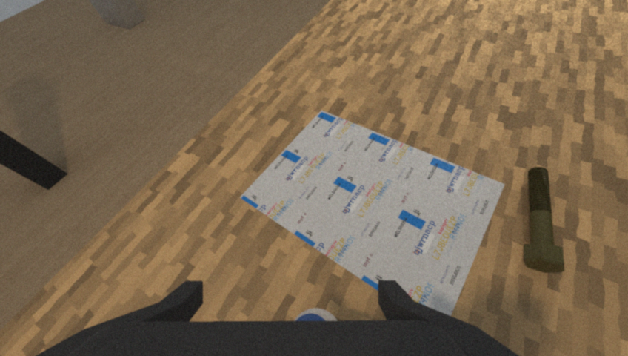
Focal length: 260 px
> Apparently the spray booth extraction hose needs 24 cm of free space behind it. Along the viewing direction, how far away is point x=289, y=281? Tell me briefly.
Somewhere near 31.1 cm.
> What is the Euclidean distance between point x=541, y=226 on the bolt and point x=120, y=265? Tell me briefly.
About 51.3 cm.
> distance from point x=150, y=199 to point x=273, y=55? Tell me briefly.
~171.3 cm
